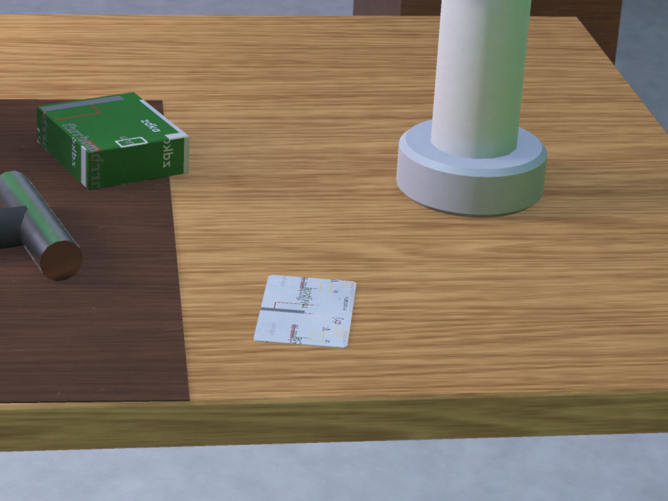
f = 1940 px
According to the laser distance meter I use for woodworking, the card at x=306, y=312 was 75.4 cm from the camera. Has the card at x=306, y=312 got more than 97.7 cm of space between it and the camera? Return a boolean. False
